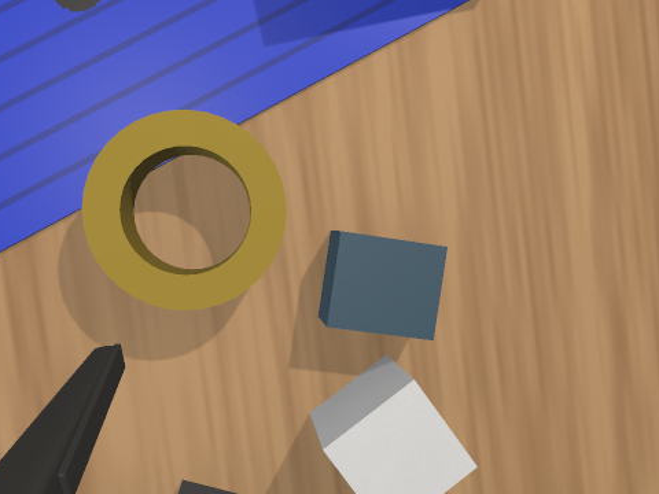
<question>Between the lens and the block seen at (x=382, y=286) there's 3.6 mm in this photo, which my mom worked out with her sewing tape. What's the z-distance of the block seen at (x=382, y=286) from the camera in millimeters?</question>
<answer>3.6 mm can't be right. It looks like about 156 mm.</answer>
